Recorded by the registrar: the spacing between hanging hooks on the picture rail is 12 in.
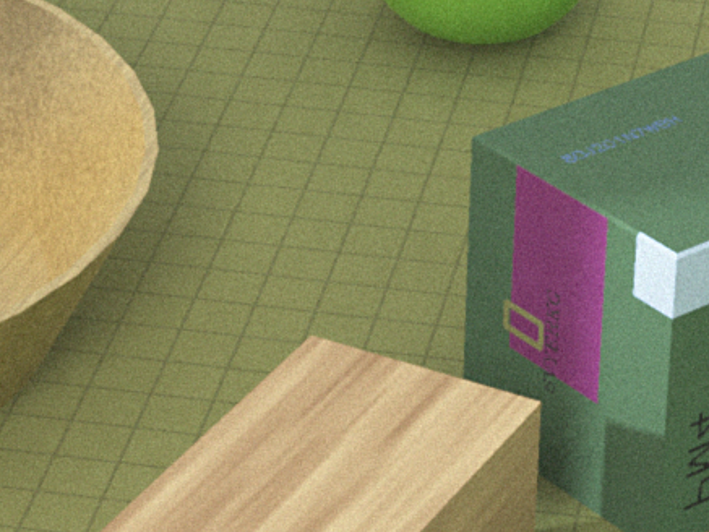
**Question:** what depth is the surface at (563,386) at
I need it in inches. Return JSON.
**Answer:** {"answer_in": 32}

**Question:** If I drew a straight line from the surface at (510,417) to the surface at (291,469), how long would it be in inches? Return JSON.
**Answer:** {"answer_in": 1.9}

